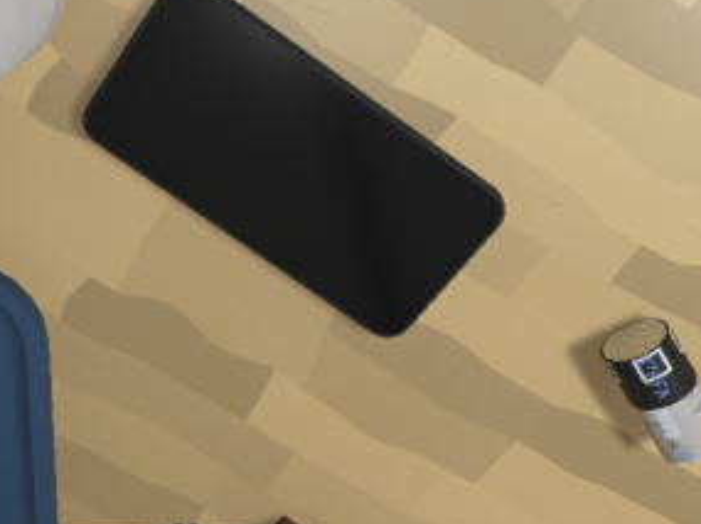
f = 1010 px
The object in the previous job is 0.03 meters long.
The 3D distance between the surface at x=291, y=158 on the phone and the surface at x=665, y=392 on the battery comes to 0.16 meters.
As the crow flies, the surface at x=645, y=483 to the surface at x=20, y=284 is 0.26 meters.
